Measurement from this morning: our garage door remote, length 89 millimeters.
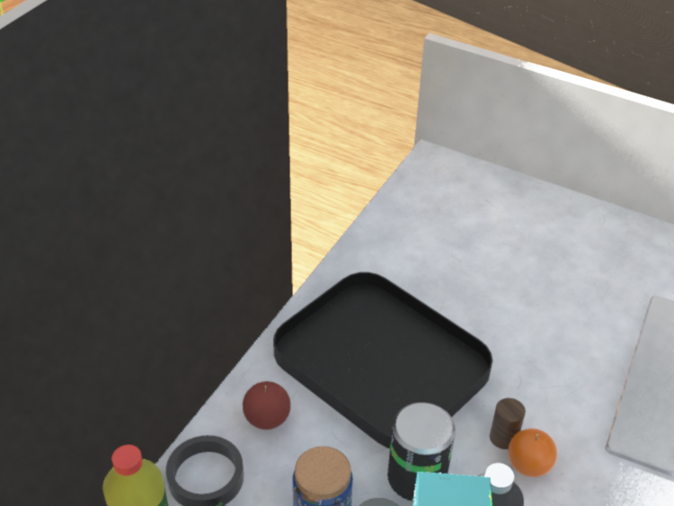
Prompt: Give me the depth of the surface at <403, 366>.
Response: 1286 millimeters.

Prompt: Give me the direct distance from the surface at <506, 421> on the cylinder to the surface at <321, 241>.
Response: 1700 millimeters.

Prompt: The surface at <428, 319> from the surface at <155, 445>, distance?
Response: 717 millimeters.

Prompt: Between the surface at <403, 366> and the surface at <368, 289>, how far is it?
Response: 153 millimeters.

